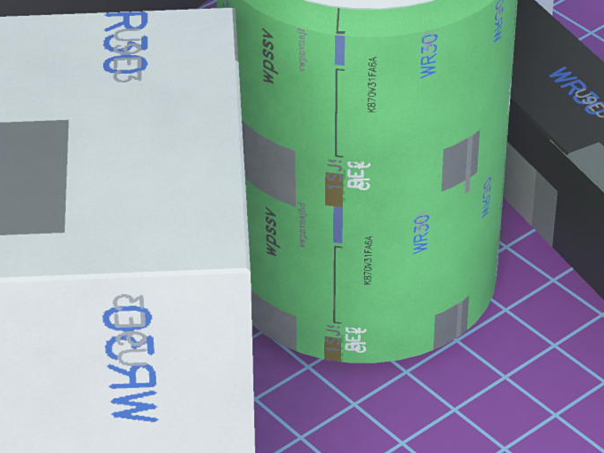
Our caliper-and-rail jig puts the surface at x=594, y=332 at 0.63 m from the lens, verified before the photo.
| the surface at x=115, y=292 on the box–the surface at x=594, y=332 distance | 0.22 m |
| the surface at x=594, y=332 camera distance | 0.63 m |
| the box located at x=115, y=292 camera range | 0.44 m |
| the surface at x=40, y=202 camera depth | 0.46 m |
